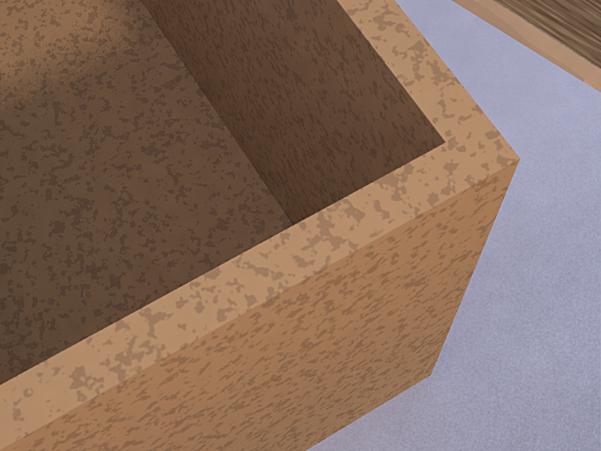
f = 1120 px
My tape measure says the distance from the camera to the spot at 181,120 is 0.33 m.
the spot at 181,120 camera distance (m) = 0.33
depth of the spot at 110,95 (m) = 0.33
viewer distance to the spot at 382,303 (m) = 0.22
